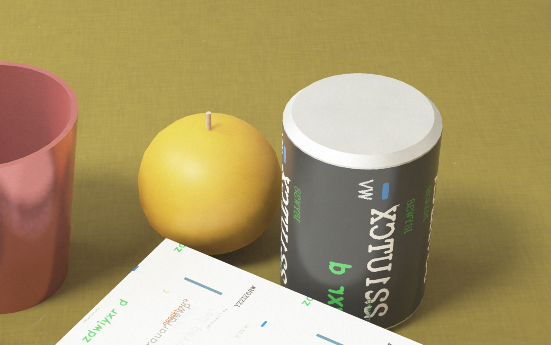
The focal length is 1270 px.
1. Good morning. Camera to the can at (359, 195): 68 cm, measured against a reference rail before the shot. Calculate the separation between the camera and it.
68 cm.
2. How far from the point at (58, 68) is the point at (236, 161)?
It comes to 27 cm.
